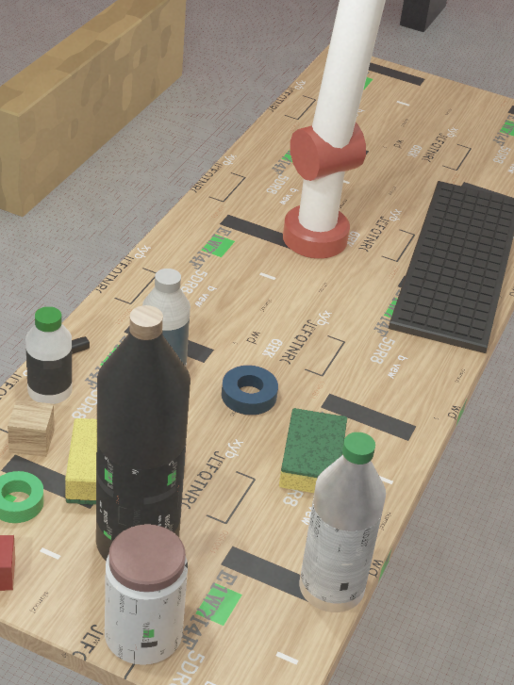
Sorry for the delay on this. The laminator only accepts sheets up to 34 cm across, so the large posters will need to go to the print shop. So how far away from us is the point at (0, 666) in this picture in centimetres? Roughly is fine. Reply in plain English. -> That's 195 cm.
